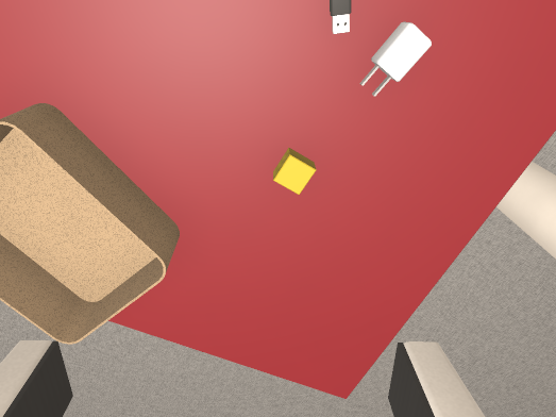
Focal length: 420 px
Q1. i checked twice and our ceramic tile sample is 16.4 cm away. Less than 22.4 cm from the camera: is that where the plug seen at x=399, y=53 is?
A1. No

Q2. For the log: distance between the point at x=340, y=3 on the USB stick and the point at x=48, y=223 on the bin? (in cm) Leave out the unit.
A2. 31

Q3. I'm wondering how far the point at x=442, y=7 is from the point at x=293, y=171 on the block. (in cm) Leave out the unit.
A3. 15.9

